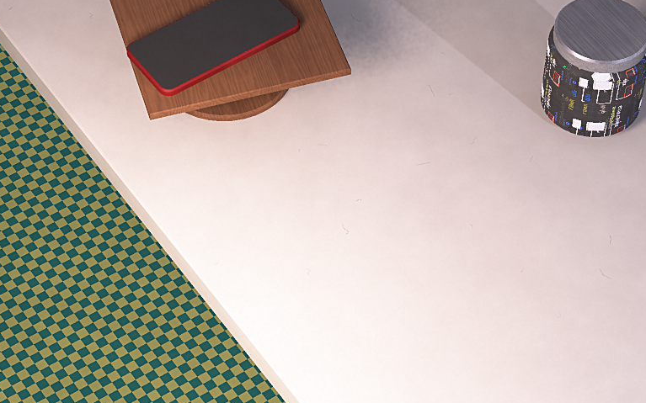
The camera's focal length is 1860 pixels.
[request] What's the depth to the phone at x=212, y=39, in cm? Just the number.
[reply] 161
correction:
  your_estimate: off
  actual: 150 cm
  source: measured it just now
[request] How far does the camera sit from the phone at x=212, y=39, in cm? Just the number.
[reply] 150
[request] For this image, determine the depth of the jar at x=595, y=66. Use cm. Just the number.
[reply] 146
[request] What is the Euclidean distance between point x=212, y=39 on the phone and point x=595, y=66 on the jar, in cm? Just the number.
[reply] 31
